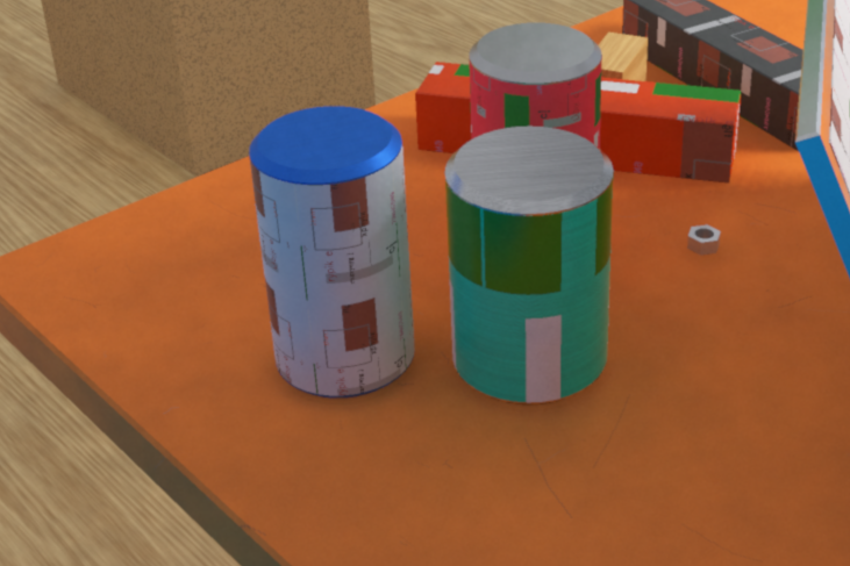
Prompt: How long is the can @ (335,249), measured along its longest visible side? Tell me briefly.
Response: Roughly 5.2 in.

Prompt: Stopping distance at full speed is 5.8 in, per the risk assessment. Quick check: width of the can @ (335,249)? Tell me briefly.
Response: About 2.5 in across.

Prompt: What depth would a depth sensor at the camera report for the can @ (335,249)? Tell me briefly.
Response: Estimated at 22.5 in.

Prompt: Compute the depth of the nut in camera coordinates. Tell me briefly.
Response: Maybe 28.3 in.

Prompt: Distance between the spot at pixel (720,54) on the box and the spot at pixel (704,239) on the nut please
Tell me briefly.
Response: 7.2 in or so.

